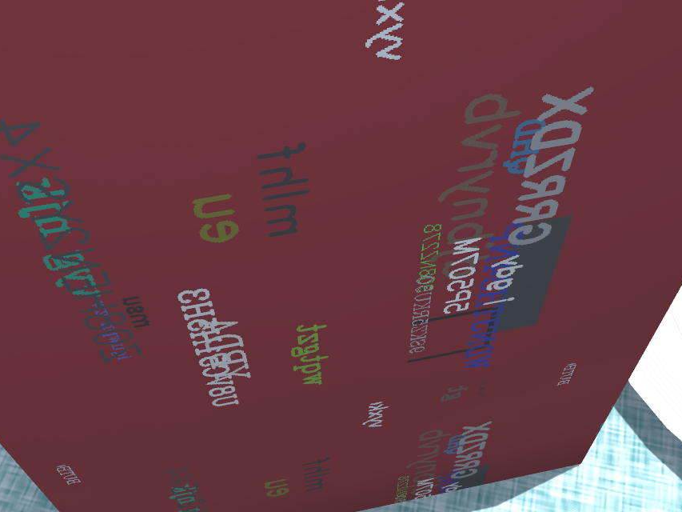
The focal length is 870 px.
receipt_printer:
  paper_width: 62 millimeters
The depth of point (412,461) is 248 millimeters.
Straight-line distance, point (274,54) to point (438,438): 149 millimeters.
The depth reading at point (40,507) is 278 millimeters.
